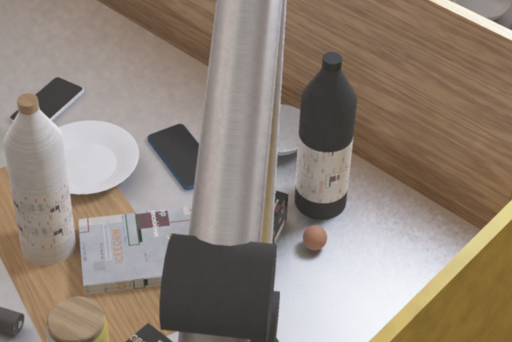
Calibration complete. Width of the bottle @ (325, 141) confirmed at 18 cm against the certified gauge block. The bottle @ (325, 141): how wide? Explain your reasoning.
Physical span = 18.0 cm (from the question)
Answer: 18.0 cm
